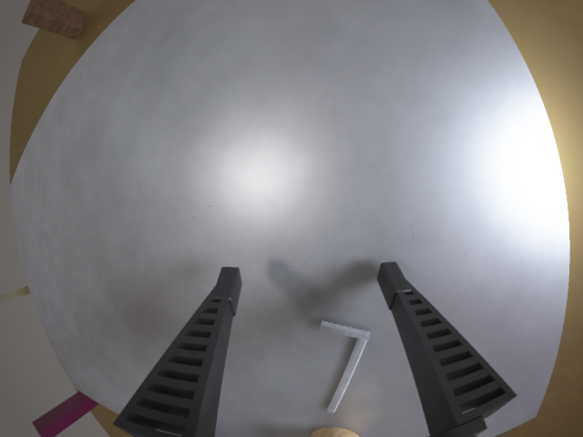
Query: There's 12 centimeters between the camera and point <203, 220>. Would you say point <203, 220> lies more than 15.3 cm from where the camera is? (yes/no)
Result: no
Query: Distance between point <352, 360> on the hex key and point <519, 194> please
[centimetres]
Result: 11.1 cm
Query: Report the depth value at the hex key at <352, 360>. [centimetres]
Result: 10.3 cm
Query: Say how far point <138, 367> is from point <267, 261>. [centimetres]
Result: 17.2 cm
